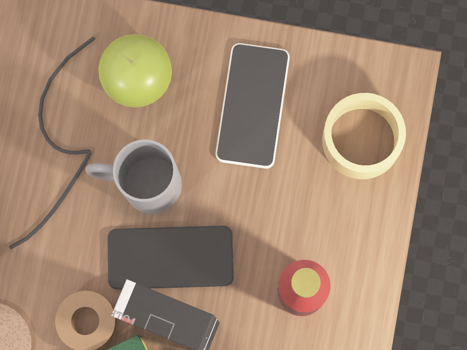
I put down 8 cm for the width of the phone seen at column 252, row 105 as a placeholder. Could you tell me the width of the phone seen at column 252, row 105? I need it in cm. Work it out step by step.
Distance ≈ 142.4 cm
Edge pixels: (223, 101), (281, 109)
Size in the image = √((281 − 223)² + (109 − 101)²) = 59 px
Focal length ≈ 1220 px
Physical size = distance × size in the image ÷ focal length = 142.4 × 59 ÷ 1220 = 6.9 cm
